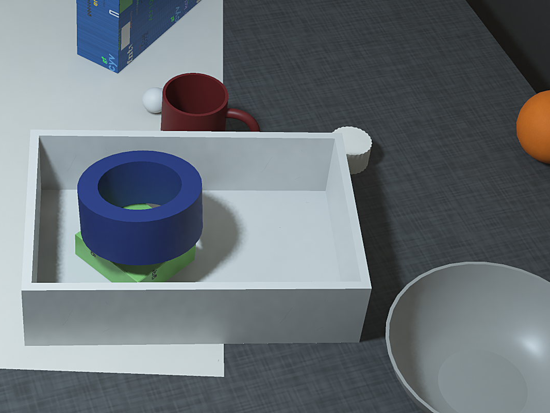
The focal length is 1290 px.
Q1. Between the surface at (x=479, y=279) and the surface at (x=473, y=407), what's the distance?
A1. 12.1 centimetres

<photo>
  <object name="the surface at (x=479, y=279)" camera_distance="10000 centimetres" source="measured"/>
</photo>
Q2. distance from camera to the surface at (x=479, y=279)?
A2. It looks closer to 118.2 centimetres, so I'd double-check that 10000 centimetres.

